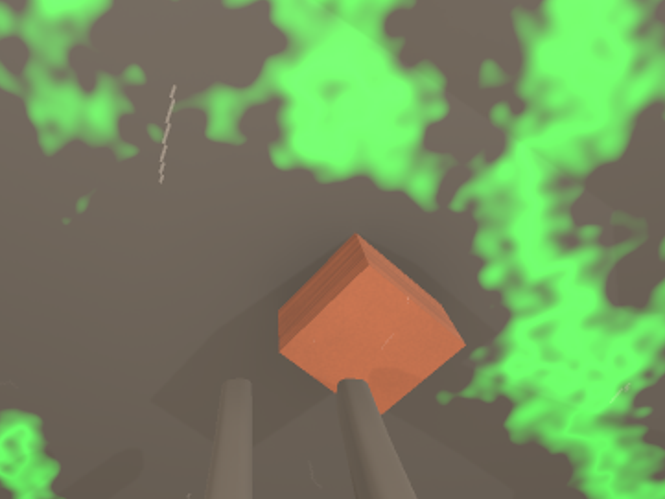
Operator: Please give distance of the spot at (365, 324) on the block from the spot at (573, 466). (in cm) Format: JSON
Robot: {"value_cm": 9.4}
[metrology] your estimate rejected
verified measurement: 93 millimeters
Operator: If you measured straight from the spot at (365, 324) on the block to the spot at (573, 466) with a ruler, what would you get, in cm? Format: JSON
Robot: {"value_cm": 9.3}
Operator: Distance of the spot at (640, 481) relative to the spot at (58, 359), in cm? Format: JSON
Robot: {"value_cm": 17.5}
